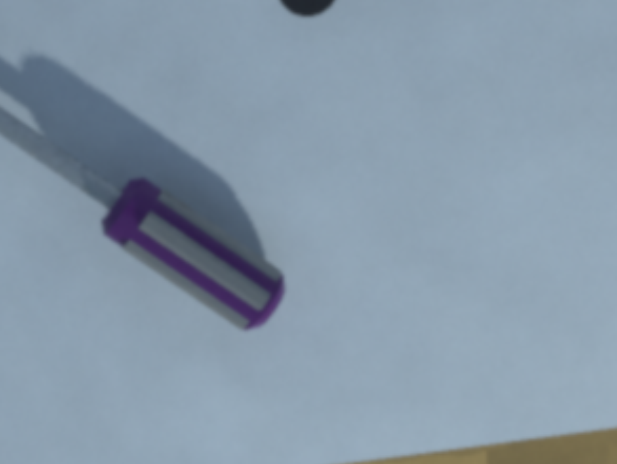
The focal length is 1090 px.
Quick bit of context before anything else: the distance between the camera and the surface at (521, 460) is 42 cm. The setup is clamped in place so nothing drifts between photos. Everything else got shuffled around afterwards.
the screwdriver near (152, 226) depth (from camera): 36 cm
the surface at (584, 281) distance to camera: 39 cm
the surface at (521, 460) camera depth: 42 cm
